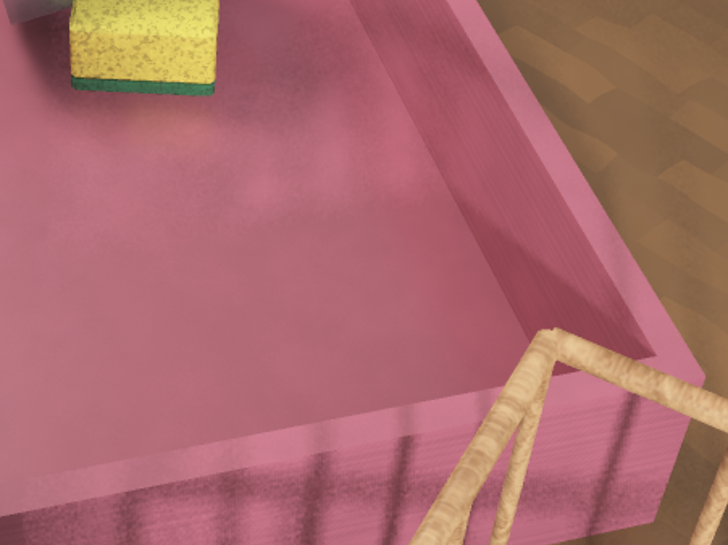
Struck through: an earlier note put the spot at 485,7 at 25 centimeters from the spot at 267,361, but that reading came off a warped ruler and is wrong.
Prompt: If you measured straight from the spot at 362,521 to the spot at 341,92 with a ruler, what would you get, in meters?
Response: approx. 0.245 metres

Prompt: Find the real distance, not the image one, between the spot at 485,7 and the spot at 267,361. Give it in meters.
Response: approx. 0.239 metres

